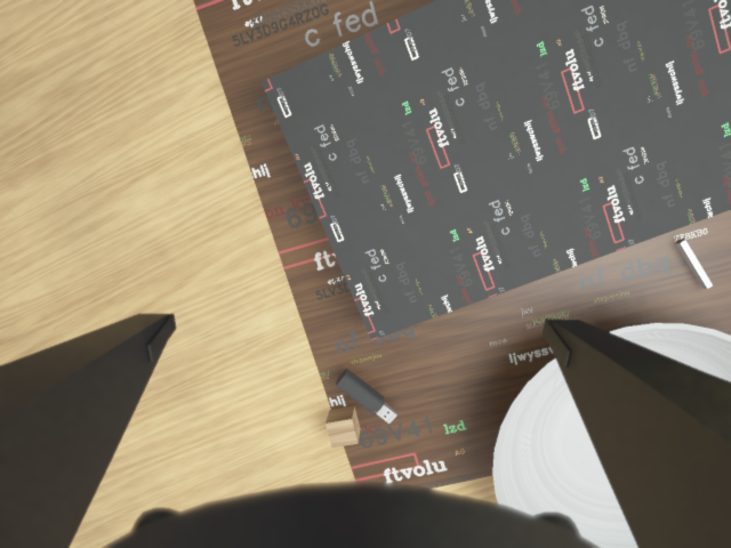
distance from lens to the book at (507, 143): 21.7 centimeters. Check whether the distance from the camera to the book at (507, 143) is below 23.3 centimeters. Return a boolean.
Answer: true
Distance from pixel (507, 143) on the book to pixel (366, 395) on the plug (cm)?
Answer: 15.3 centimeters
